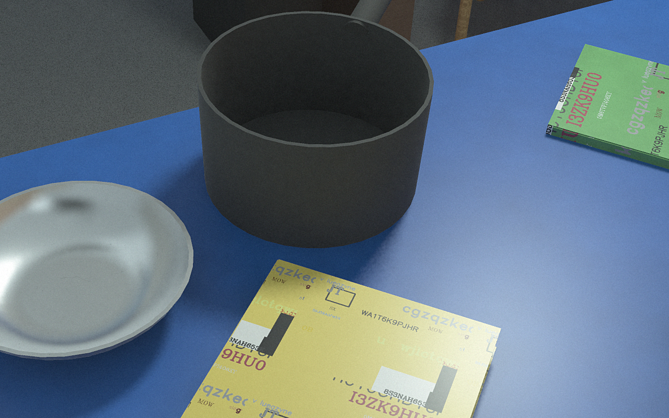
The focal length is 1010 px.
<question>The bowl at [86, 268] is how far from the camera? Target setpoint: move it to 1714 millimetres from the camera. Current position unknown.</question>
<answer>694 millimetres</answer>
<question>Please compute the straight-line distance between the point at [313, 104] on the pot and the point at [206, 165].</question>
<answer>135 millimetres</answer>
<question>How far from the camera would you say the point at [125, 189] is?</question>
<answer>713 millimetres</answer>
